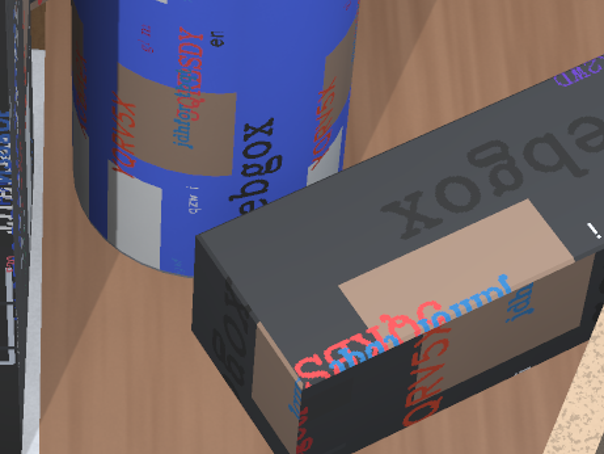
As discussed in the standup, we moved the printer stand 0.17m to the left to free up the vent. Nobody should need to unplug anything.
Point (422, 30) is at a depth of 0.802m.
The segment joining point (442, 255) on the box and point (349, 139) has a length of 0.077m.
